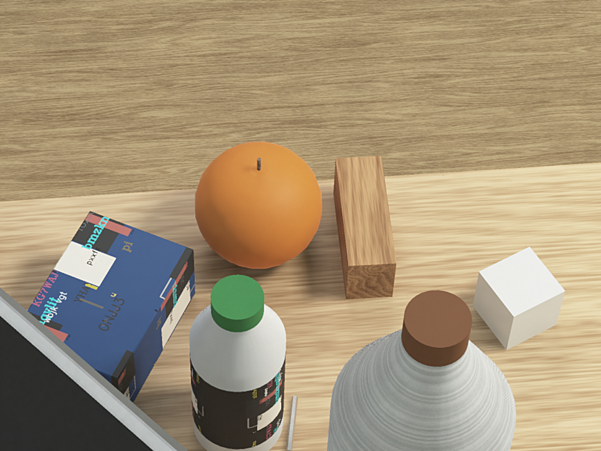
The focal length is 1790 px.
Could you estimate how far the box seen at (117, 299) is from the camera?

109.5 cm.

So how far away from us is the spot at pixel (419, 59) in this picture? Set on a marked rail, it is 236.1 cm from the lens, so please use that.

From what you told me, 236.1 cm.

